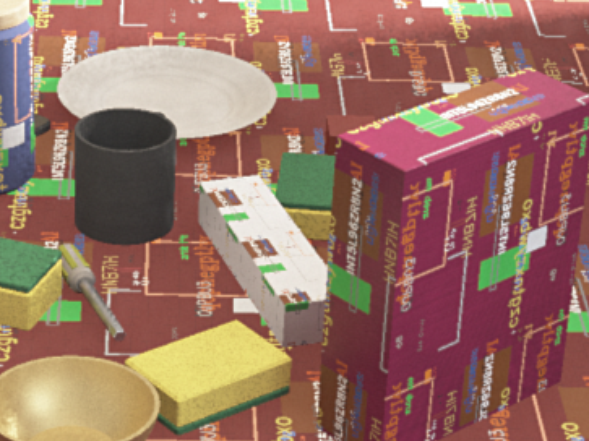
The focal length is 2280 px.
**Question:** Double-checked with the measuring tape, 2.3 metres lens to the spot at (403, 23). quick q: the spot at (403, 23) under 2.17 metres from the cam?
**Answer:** no

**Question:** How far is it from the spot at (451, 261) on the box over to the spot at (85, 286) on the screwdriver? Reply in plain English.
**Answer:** Straight line: 0.34 metres.

